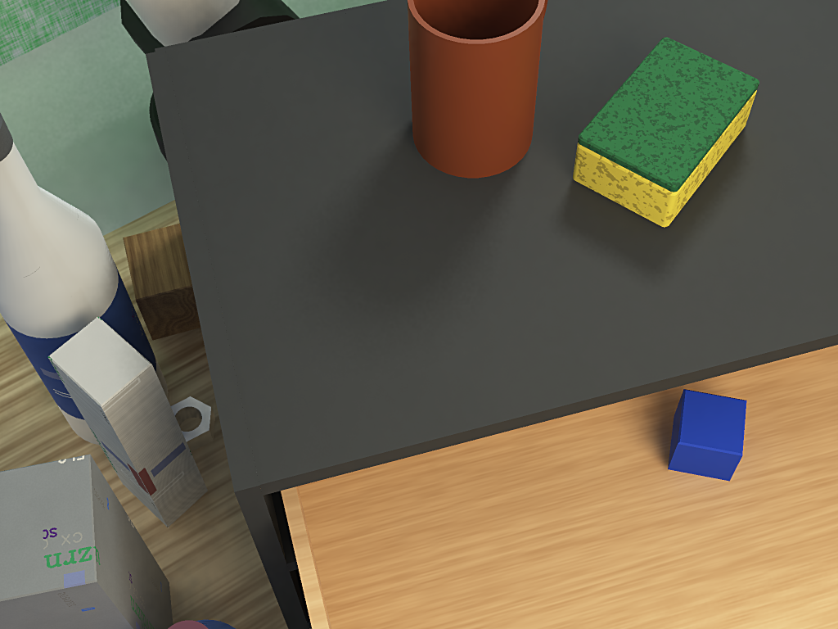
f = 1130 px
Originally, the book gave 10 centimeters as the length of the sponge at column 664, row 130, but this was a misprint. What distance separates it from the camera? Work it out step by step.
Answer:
True span ≈ 10.2 cm
Edges: (609, 198), (716, 59)
Span in the image = √((716 - 609)² + (198 - 59)²) = 175 px
Distance from the camera = focal length × true span / span in the image = 1130 × 10.2 / 175 = 65.9 cm
